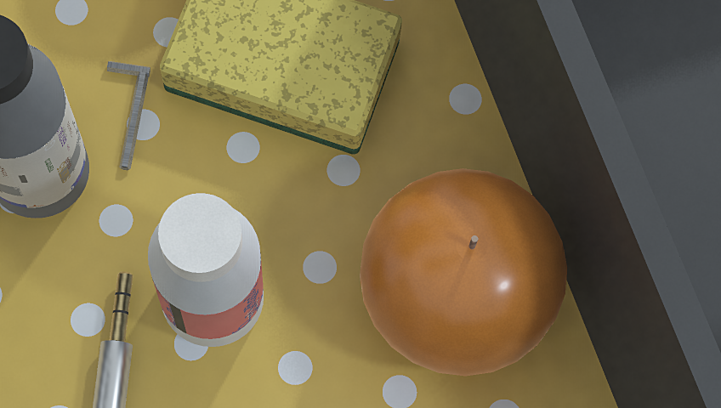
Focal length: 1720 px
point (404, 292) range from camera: 64.9 centimetres.
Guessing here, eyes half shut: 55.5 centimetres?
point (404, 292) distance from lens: 64.9 centimetres.
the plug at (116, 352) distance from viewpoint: 69.1 centimetres.
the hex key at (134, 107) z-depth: 73.2 centimetres.
